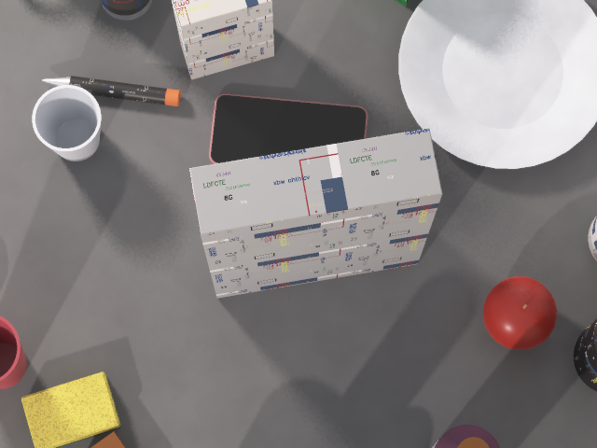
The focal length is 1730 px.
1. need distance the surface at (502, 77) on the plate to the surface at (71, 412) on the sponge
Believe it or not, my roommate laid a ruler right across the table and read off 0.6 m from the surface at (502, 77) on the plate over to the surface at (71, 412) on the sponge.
0.6 m.
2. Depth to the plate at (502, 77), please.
1.93 m.
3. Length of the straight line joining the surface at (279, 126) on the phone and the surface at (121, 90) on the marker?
0.18 m.
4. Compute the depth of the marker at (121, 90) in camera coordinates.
1.91 m.
